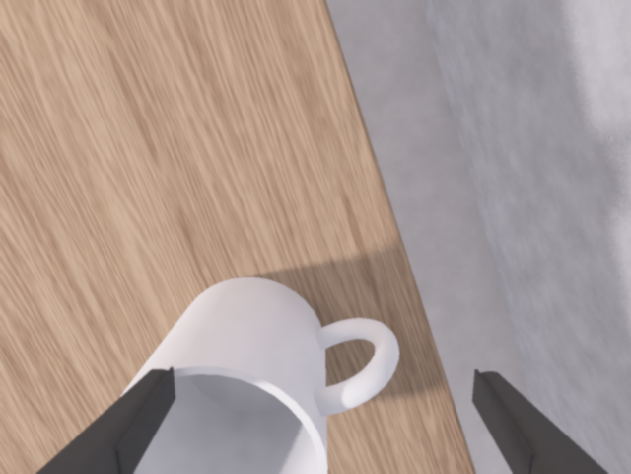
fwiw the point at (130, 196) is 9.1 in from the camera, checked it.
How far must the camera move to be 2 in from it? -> That comes to 7.1 in.
